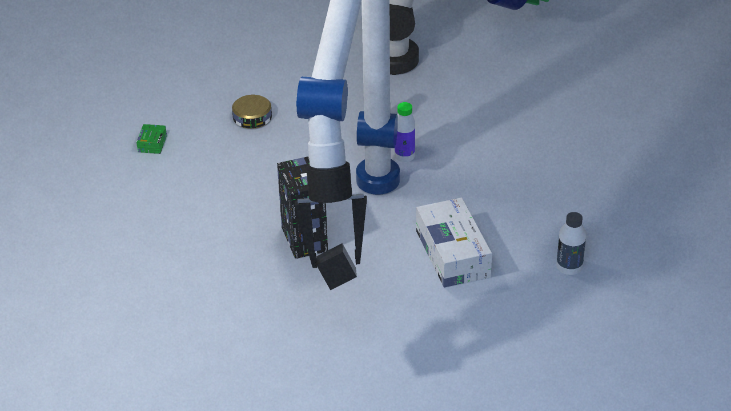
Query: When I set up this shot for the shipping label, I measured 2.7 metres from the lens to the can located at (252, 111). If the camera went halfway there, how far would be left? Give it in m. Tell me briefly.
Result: Going by the figure you gave, it's 1.35 metres.
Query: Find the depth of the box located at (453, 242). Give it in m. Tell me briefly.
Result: The z-distance from the camera to the box located at (453, 242) is 2.39 metres.
